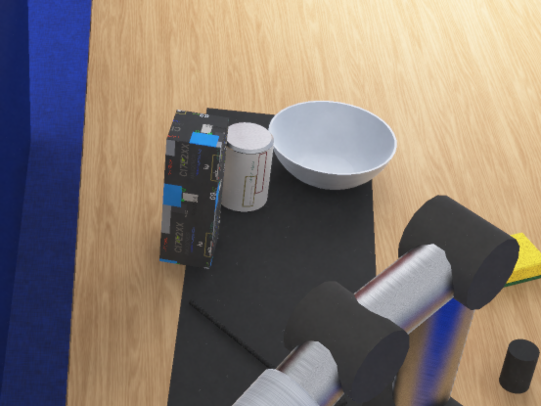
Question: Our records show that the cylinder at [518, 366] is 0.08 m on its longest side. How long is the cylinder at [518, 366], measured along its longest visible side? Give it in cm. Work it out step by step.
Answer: Actual size ≈ 8.0 cm (given)
No estimate is needed, so the answer is 8.0 cm.
